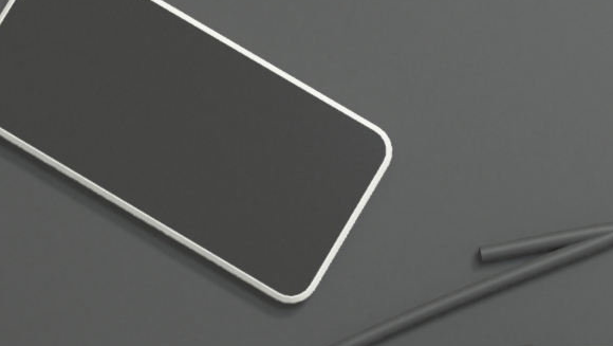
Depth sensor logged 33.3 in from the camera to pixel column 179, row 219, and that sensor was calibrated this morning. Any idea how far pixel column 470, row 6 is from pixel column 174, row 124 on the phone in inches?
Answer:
around 4.3 in
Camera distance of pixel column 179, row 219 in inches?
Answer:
33.3 in
